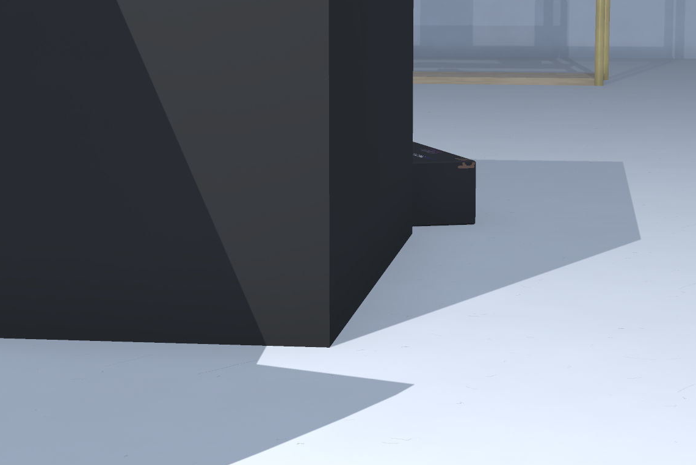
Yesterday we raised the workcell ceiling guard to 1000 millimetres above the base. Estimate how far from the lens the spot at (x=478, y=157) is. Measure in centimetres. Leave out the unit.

132.9

